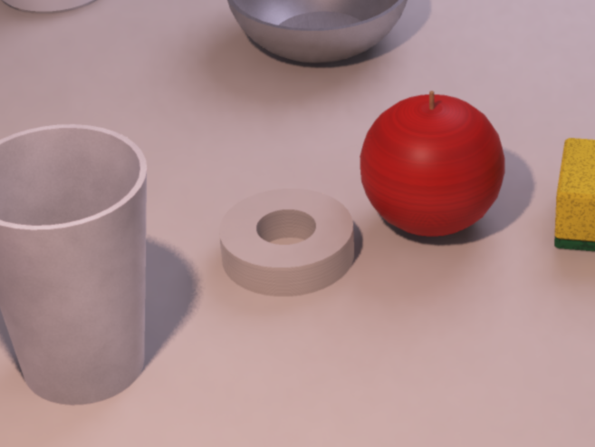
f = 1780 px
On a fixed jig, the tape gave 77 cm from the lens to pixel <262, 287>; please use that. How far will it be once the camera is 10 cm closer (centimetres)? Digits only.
67
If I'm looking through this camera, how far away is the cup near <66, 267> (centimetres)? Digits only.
67
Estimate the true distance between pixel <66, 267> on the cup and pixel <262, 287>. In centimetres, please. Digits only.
12.3
